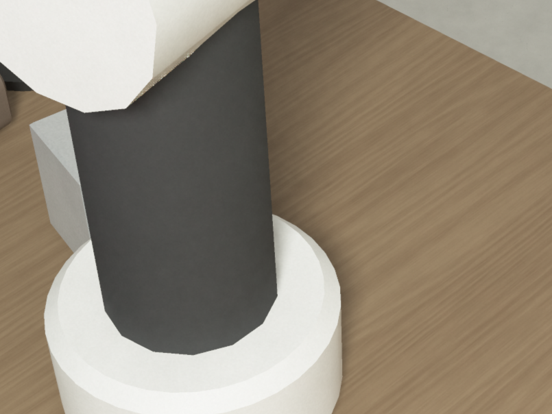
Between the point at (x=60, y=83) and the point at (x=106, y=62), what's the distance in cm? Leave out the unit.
1.7
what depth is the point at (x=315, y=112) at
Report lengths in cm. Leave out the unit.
43.9
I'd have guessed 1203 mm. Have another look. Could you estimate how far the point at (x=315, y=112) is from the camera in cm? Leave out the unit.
43.9
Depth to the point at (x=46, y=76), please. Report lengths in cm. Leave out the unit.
25.7
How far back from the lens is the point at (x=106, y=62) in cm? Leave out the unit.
24.3
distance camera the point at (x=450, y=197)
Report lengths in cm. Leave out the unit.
40.5
